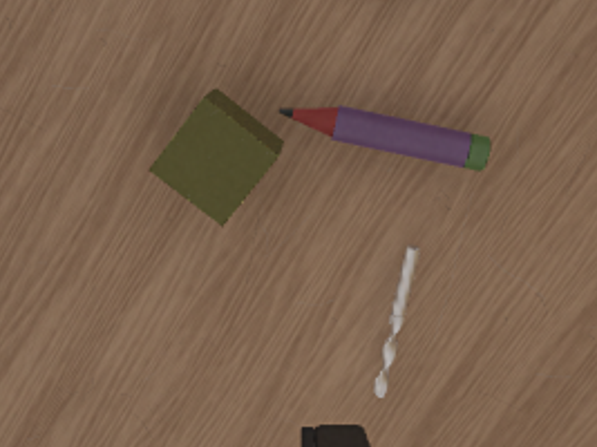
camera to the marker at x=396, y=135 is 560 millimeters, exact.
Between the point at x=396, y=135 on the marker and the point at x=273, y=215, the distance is 105 millimeters.
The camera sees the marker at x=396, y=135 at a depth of 560 millimeters.
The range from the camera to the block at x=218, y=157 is 532 millimeters.
